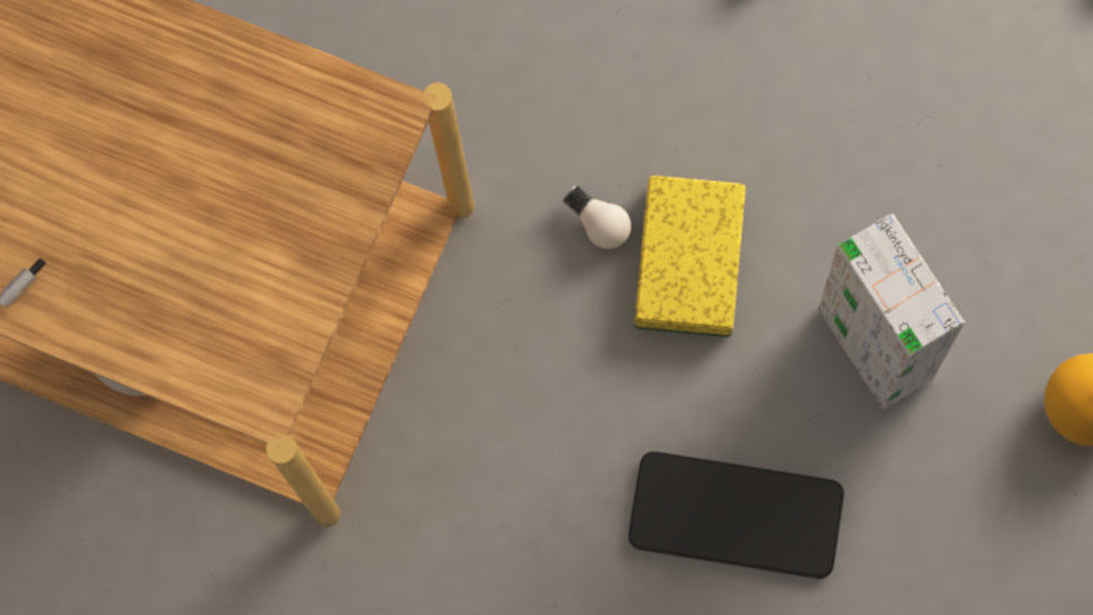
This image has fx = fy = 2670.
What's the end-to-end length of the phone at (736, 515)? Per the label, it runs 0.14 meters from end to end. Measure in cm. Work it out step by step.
Real size = 14.0 cm (your figure)
No estimate is needed, so the answer is 14.0 cm.
